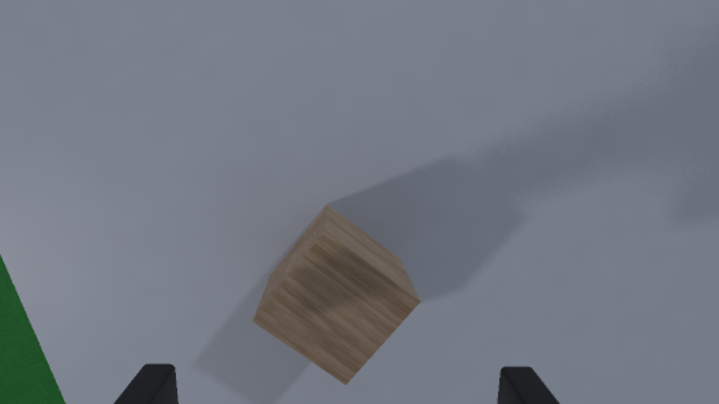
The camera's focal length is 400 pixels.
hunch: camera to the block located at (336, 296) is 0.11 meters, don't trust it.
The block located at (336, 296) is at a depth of 0.159 meters.
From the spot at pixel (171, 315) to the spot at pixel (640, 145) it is 0.25 meters.
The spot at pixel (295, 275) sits 0.156 meters from the camera.
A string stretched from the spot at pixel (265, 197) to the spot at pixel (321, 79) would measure 0.062 meters.
